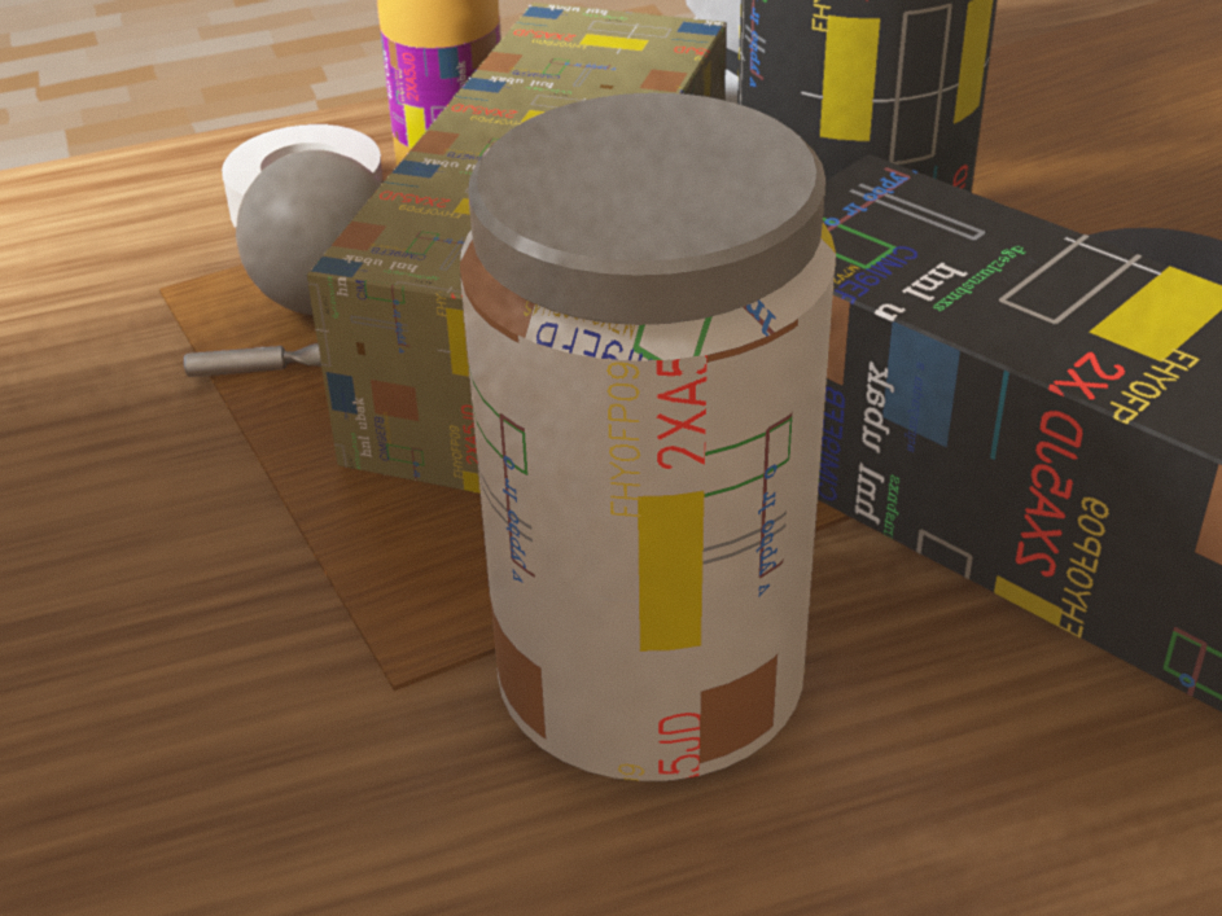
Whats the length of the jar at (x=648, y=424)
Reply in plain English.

I'd say 16.4 centimetres.

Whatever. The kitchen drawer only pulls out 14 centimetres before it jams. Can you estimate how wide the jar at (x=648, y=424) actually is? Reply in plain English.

It measures about 7.7 centimetres.

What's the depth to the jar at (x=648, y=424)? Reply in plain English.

I'd estimate 34.5 centimetres.

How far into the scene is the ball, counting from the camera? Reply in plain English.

Somewhere near 55.6 centimetres.

